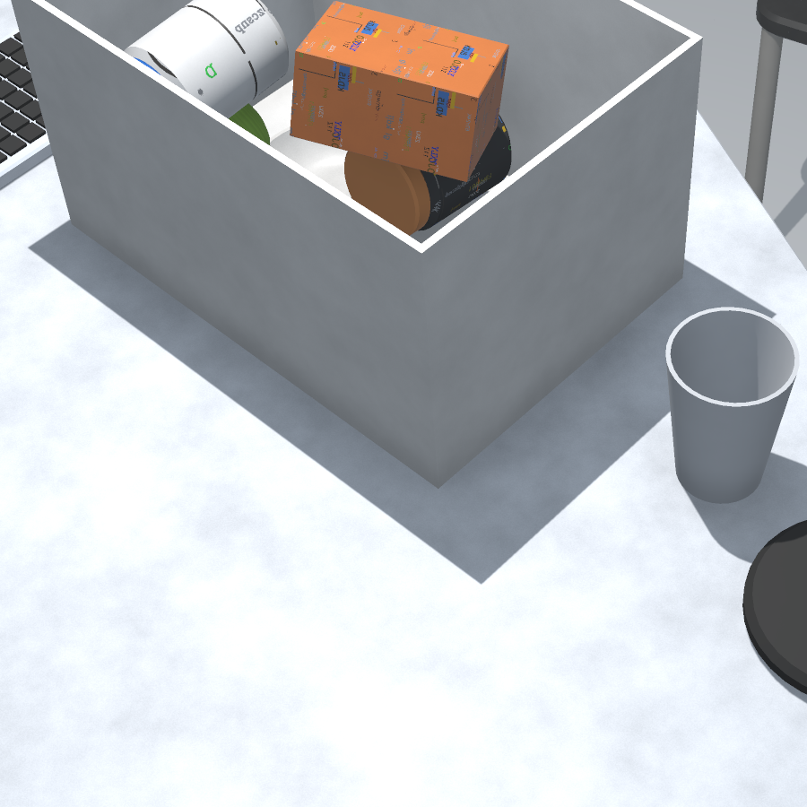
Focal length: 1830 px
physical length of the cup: 128mm.
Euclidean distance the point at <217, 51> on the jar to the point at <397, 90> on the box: 133mm.
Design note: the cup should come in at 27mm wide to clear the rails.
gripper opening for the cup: 74mm.
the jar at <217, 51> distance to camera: 1239mm.
